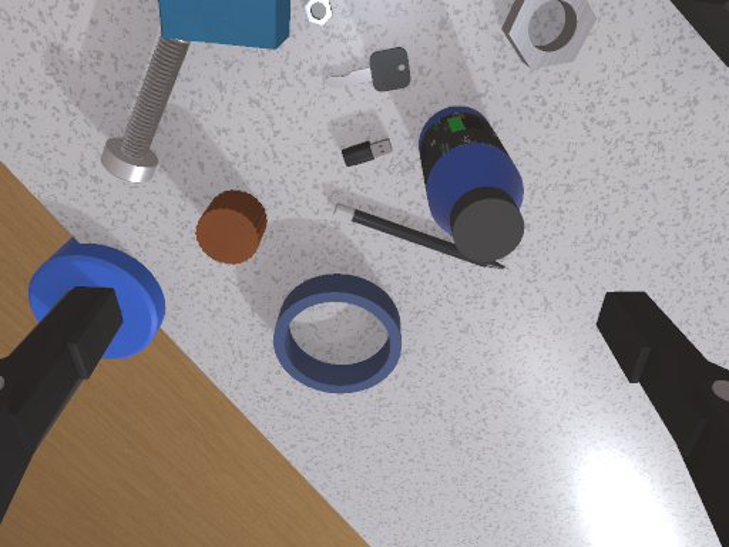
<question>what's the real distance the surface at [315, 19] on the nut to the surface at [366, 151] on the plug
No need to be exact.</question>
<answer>about 8 centimeters</answer>
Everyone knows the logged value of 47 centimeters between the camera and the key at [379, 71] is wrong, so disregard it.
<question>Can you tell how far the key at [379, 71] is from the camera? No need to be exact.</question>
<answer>about 31 centimeters</answer>
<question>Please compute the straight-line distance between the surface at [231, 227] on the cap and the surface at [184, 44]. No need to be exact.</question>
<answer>about 10 centimeters</answer>
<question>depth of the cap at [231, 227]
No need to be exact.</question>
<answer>about 33 centimeters</answer>
